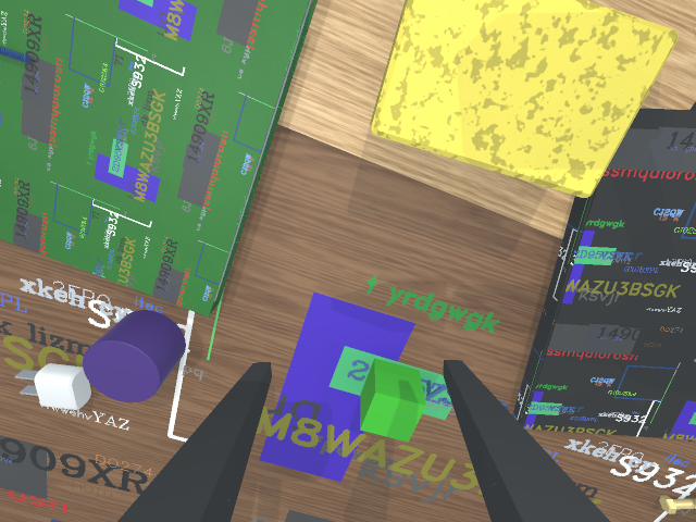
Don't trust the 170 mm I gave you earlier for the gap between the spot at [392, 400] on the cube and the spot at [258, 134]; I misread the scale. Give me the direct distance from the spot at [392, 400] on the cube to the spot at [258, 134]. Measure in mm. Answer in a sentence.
It's about 150 mm.
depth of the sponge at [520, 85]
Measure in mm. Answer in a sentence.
That's 124 mm.
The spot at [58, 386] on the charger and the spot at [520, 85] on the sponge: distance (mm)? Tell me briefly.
Close to 288 mm.
